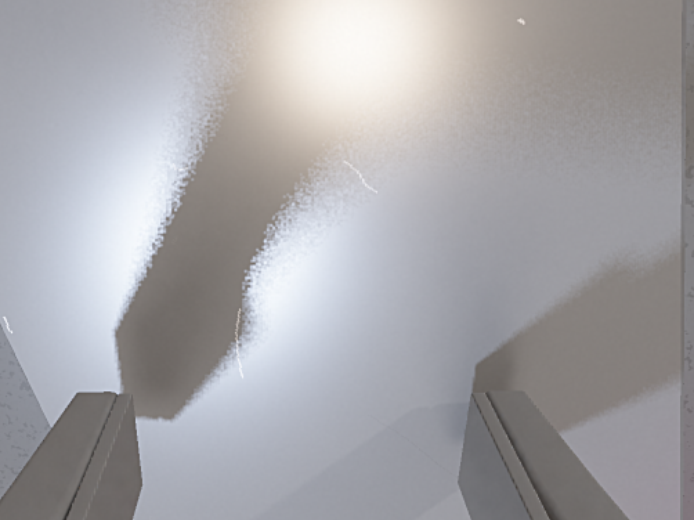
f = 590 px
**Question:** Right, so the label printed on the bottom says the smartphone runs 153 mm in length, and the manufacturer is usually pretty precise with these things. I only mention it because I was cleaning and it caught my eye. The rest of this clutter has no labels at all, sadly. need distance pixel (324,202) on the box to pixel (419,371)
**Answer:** ~28 mm

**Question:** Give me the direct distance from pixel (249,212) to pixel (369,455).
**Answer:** Roughly 42 mm in a straight line.

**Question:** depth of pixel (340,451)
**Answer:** Somewhere near 89 mm.

